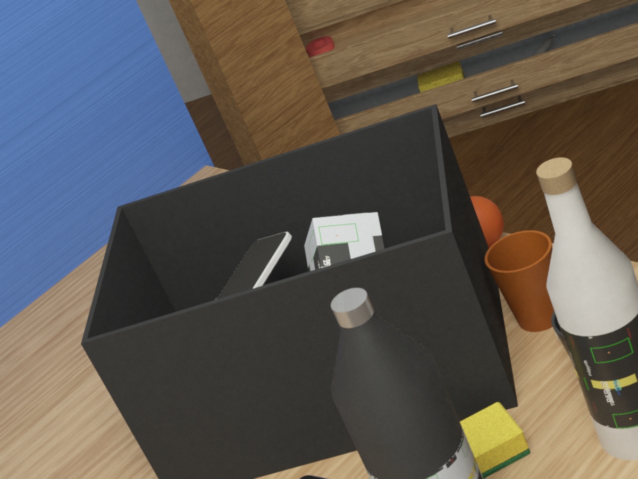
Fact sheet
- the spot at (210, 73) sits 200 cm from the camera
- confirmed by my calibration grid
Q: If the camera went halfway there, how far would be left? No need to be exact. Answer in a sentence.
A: That would be 100 cm.
